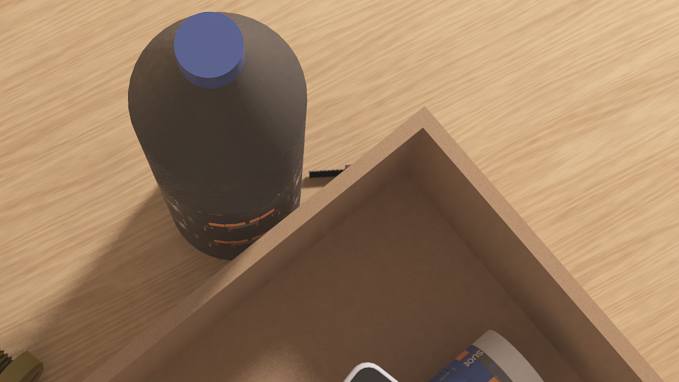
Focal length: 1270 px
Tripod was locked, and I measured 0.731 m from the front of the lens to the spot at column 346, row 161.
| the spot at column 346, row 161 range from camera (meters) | 0.731 |
